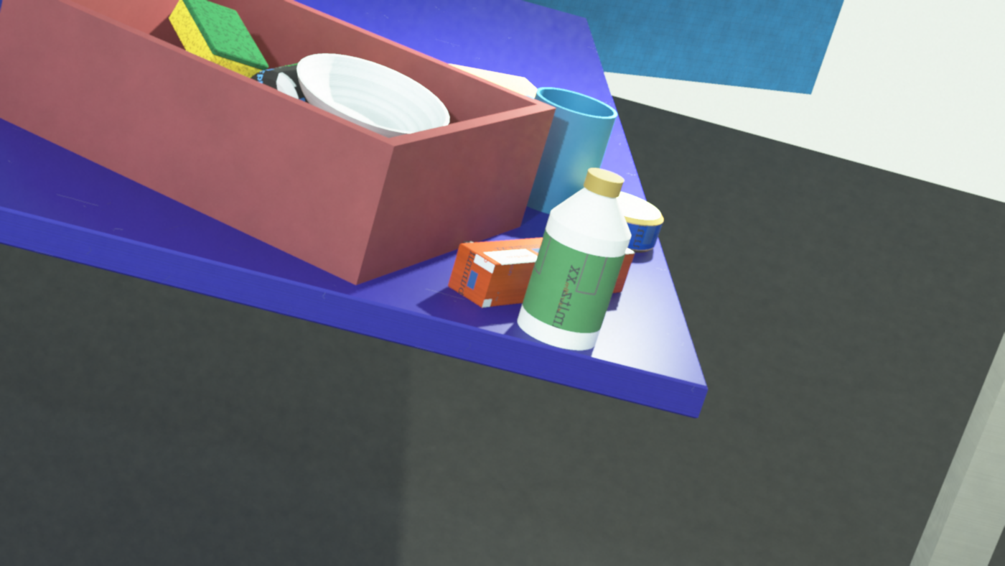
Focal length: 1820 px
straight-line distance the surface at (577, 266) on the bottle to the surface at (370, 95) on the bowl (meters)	0.32
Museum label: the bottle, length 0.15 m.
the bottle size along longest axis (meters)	0.15
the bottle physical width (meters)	0.07
